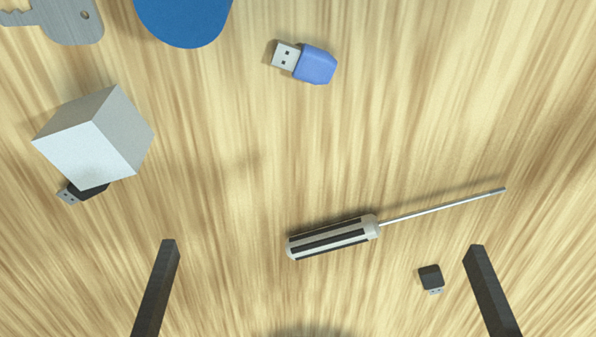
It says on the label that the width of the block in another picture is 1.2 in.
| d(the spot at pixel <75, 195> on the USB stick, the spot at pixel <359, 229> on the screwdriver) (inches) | 7.2 |
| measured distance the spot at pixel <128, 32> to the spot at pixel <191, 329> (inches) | 11.6 |
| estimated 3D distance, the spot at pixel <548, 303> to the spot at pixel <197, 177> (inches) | 13.4 |
